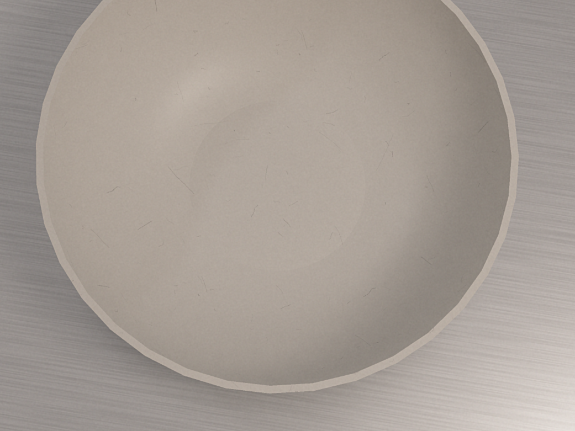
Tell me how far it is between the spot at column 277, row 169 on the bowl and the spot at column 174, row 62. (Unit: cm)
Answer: ~6.8 centimeters
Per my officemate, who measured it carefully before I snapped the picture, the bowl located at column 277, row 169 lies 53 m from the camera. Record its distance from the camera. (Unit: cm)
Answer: That 53 m doesn't fit this picture. I'd estimate 52.8 centimeters.
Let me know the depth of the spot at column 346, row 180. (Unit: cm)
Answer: ~52.7 centimeters
